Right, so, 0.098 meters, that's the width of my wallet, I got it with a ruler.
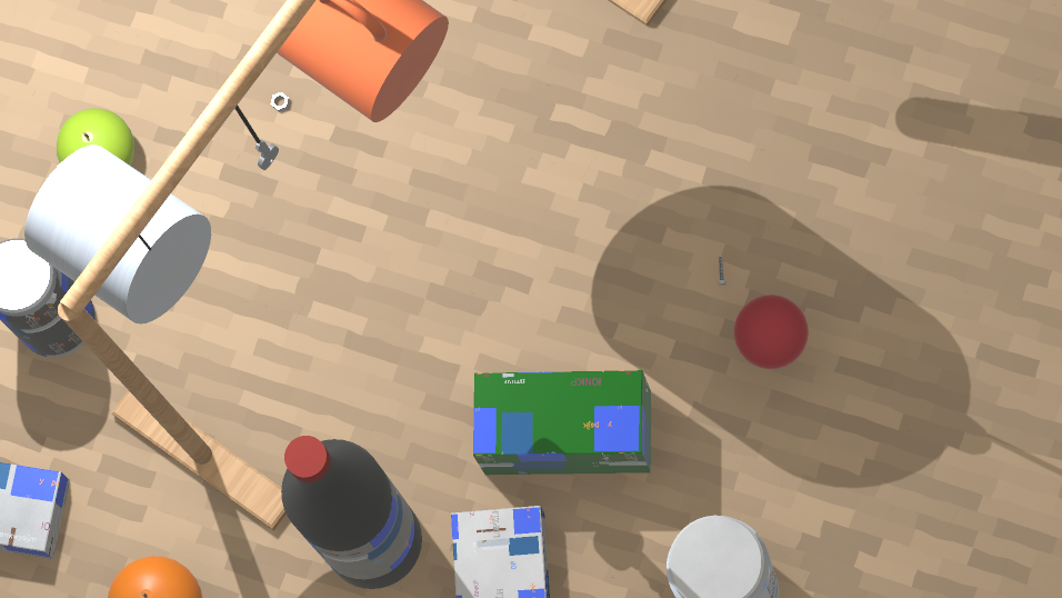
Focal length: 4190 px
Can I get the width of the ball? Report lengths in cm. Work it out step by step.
Depth: about 316.4 cm
Opposite edges: (733, 331), (808, 331)
Apparent size = 808 - 733 = 75 px
Real size = depth * apparent size / focal length = 316.4 * 75 / 4190 = 5.7 cm
